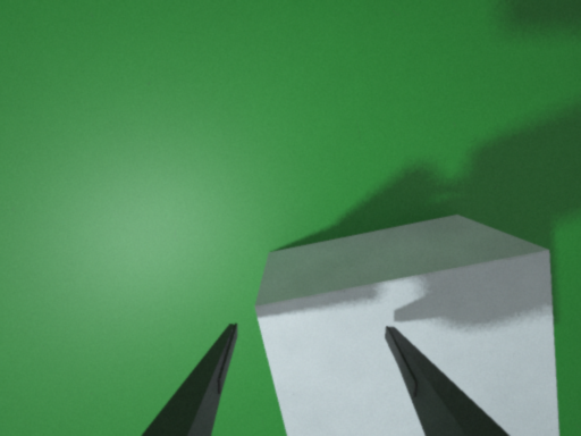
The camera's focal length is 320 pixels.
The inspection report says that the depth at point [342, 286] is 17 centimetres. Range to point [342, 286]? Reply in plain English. 17 centimetres.
